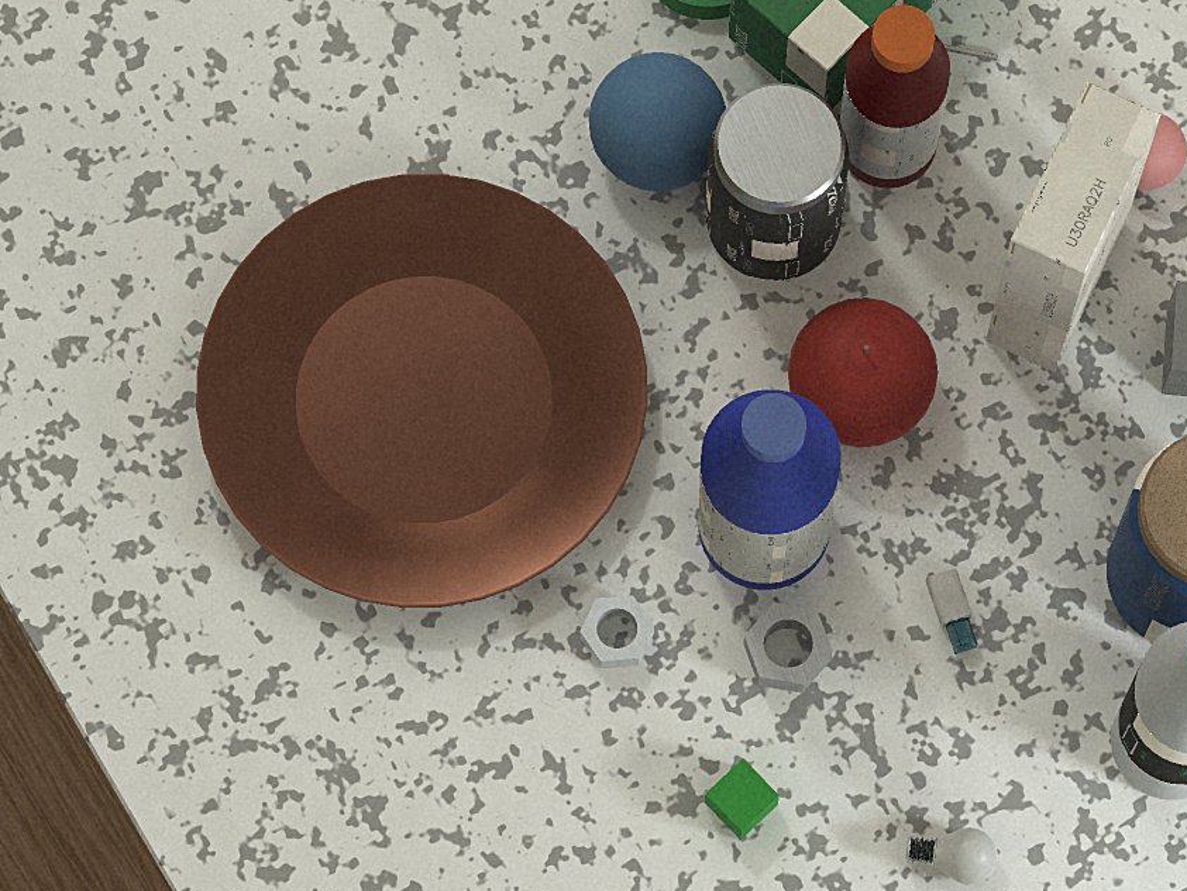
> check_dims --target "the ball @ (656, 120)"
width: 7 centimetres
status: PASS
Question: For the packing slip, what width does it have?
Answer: 7 centimetres

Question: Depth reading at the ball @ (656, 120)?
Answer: 249 centimetres

